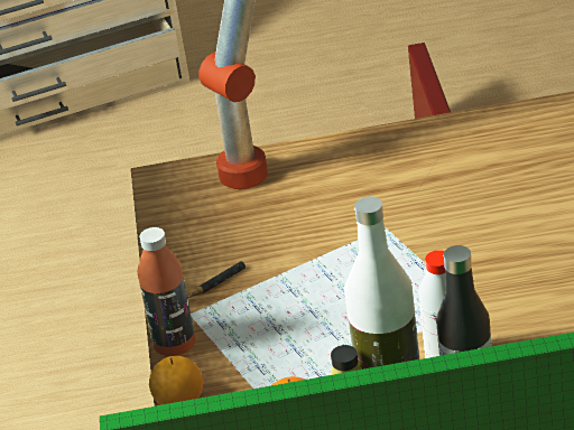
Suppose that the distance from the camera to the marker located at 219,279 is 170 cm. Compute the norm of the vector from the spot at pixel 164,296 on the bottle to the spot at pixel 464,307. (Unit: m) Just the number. 0.29
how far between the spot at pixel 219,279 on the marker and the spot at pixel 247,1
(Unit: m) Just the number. 0.27
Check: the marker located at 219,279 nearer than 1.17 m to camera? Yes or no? No
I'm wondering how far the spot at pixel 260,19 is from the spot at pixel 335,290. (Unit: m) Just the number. 1.55
